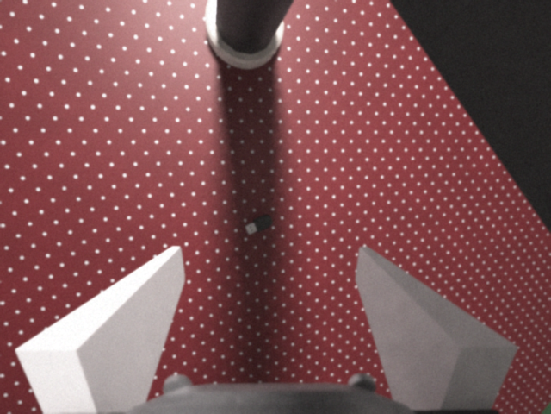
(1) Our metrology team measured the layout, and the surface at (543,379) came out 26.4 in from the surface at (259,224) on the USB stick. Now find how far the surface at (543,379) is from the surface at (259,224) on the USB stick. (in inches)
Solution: 26.4 in
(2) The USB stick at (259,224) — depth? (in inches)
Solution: approx. 14.7 in
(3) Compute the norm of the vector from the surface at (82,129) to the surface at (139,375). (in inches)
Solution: approx. 12.7 in
